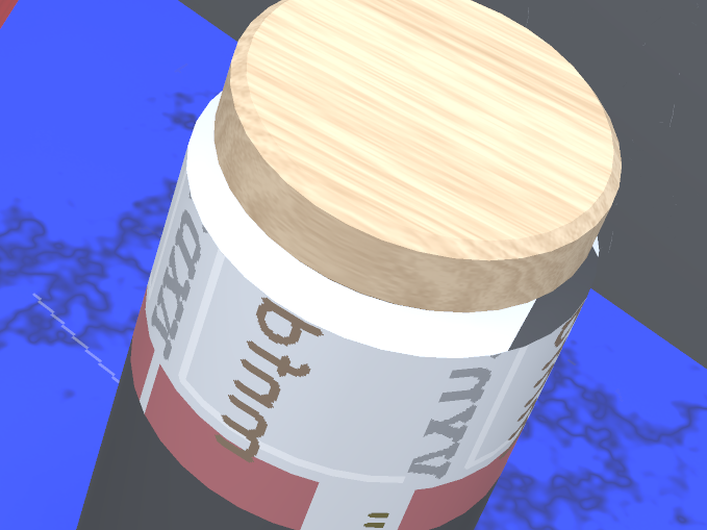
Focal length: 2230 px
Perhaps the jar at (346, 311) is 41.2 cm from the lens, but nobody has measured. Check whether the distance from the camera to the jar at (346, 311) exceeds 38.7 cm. No
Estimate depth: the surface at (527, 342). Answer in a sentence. The distance between the lens and the surface at (527, 342) is 33.5 cm.
